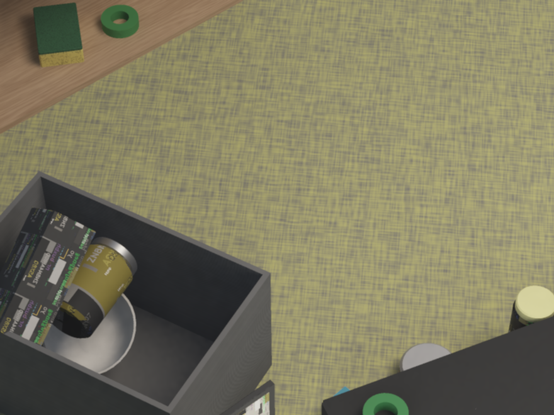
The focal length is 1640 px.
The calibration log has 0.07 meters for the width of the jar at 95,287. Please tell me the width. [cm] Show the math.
Physical size ≈ 7.0 cm (your figure)
There's nothing to calculate: the width is 7.0 cm.
